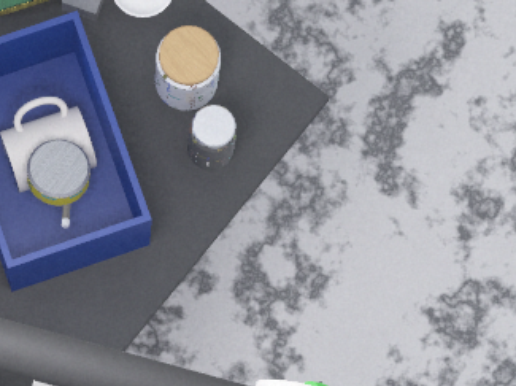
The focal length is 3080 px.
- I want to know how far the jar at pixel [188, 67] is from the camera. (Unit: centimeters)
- About 411 cm.
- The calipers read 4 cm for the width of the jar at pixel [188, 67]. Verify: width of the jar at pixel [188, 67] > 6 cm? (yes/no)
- No.
